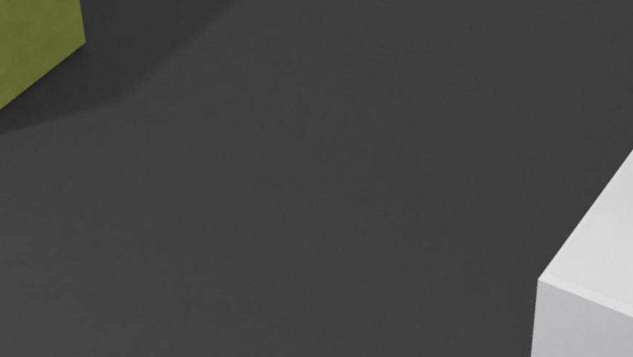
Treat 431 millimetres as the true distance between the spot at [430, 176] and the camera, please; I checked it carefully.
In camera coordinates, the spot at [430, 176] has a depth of 431 millimetres.
